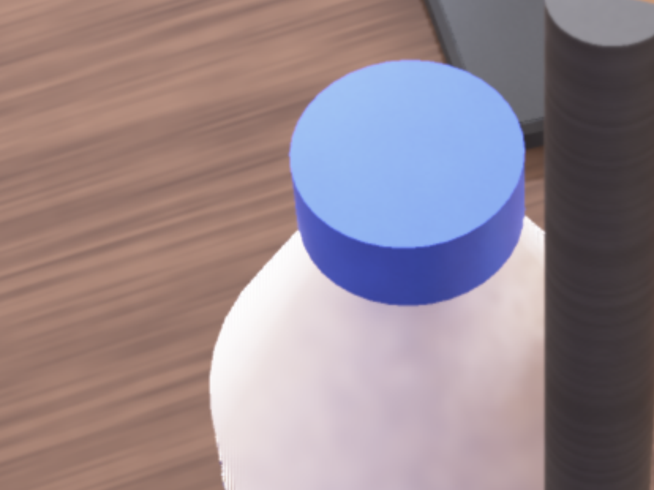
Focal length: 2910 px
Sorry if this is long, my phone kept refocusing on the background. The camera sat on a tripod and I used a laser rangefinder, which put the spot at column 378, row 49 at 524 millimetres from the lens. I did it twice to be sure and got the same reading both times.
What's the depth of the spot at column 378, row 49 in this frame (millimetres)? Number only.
524
